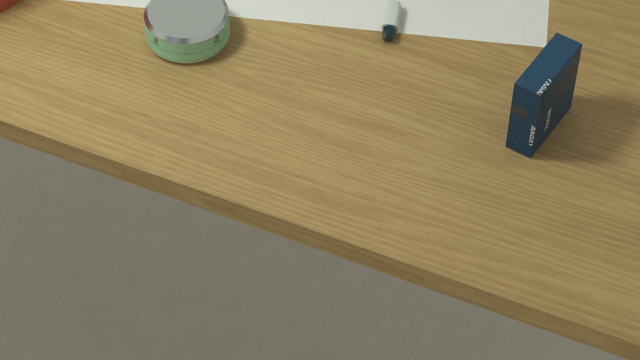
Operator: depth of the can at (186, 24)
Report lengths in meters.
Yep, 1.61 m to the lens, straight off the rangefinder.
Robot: 1.61 m.
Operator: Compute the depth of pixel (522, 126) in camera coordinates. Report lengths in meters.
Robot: 1.52 m.
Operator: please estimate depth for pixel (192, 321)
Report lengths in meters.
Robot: 2.28 m.
